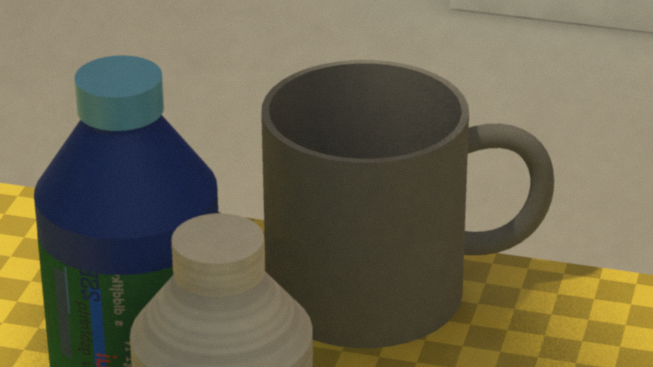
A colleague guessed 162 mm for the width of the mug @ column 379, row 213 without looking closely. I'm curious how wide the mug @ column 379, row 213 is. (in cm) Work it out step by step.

Distance from the camera: about 84.9 cm
Endpoints: (263, 206), (552, 199)
Size in the image = sqrt((552 - 263)^2 + (206 - 199)^2) = 289 px
Focal length: about 2110 px
True size = distance from the camera * size in the image / focal length = 84.9 * 289 / 2110 = 11.6 cm
